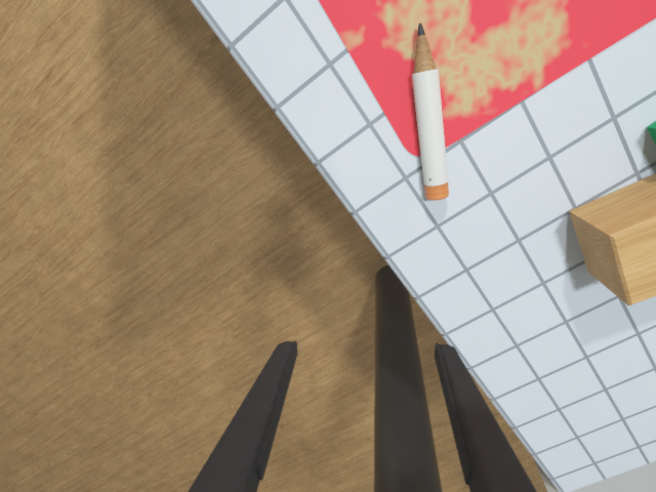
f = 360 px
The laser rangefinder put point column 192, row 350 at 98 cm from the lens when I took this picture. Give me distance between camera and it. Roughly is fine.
98 cm

